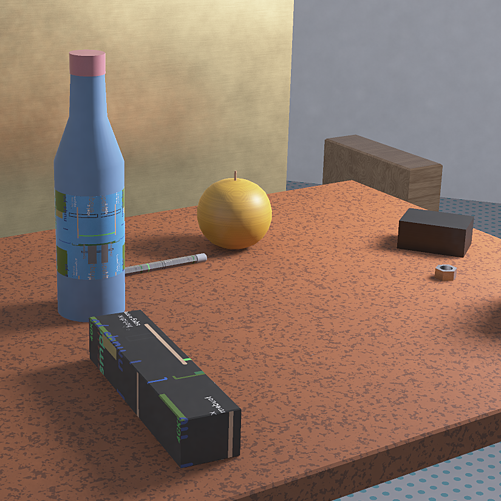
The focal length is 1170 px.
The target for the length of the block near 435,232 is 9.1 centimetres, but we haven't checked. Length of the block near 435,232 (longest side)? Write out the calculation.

Depth ≈ 122.6 cm
Opposite edges: (398, 227), (471, 237)
Apparent size = √((471 - 398)² + (237 - 227)²) = 74 px
Real size = depth · apparent size / focal length = 122.6 · 74 / 1170 = 7.8 cm
